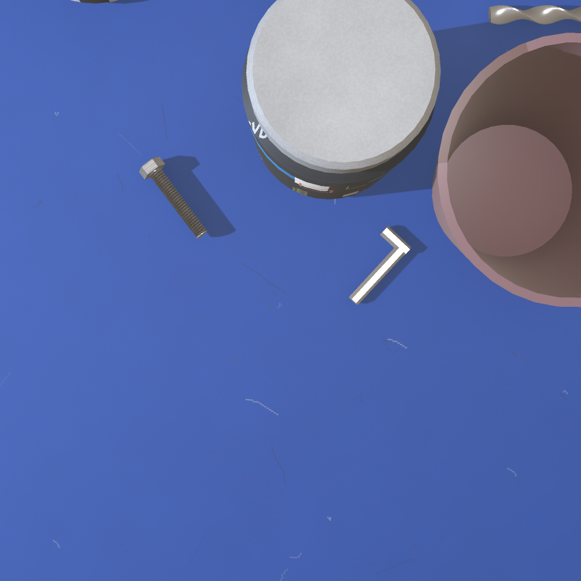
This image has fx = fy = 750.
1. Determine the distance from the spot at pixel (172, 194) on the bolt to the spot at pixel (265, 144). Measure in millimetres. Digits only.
81
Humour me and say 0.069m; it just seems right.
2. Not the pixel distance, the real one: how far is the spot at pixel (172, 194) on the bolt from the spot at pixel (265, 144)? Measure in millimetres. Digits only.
81
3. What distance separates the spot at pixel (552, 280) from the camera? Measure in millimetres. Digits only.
270
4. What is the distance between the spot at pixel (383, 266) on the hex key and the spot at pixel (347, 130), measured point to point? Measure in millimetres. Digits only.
103
